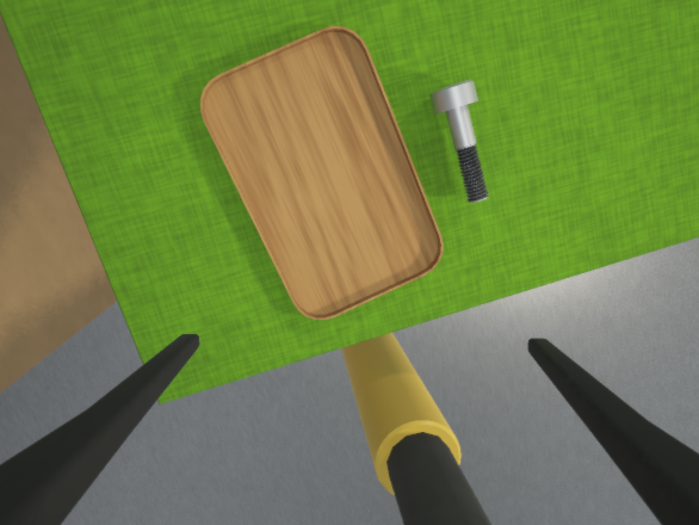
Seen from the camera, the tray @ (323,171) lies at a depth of 41 cm.
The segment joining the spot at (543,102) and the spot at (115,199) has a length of 40 cm.
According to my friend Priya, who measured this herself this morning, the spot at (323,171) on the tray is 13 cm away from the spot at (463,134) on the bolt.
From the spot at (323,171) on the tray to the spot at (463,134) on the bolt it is 13 cm.
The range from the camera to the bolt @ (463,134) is 40 cm.
